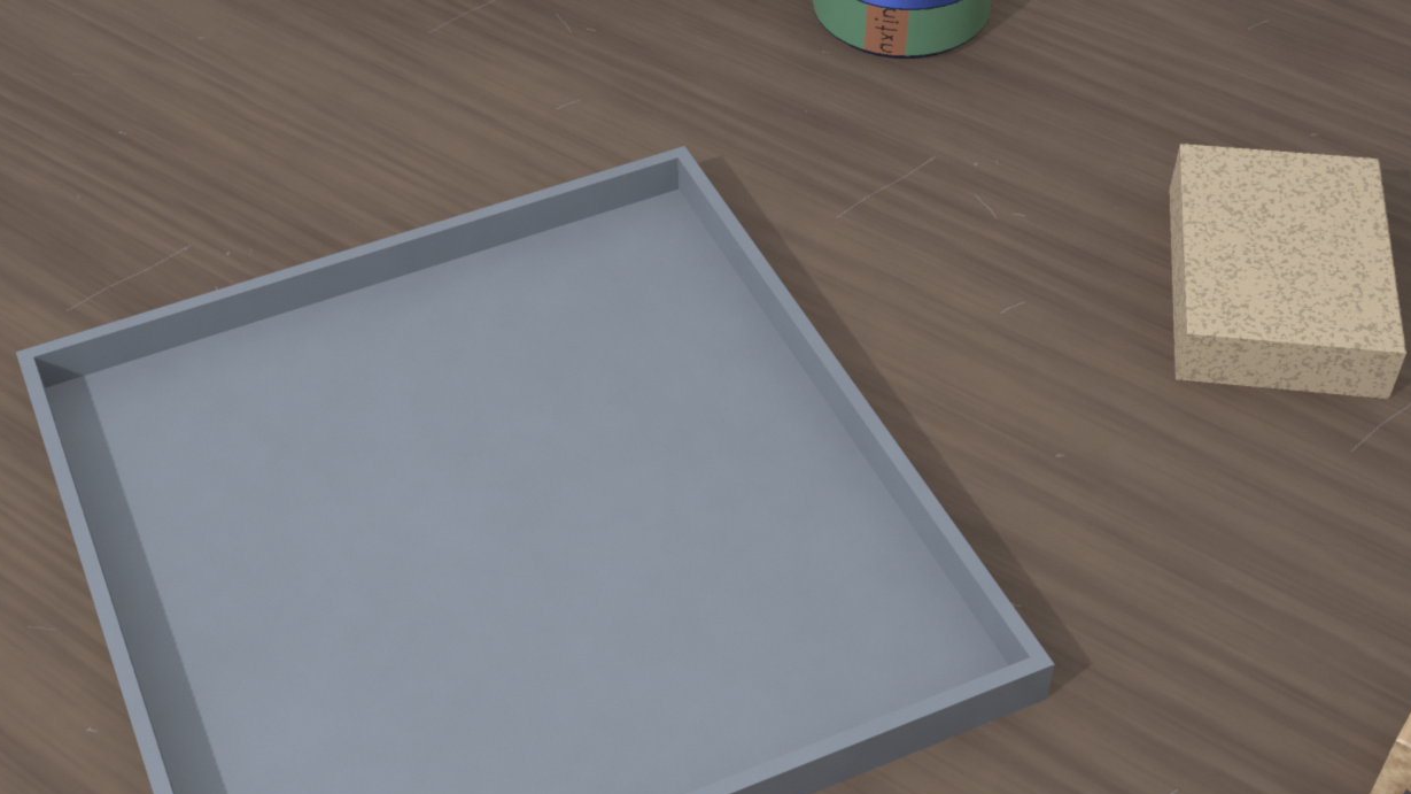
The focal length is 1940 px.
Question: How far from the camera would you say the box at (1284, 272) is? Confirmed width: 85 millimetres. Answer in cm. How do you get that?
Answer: Physical size = 8.5 cm (from the question)
Edge pixels: (1172, 262), (1396, 279)
Apparent size = sqrt((1396 - 1172)^2 + (279 - 262)^2) = 225 px
Distance = focal length * physical size / apparent size = 1940 * 8.5 / 225 = 73.3 cm
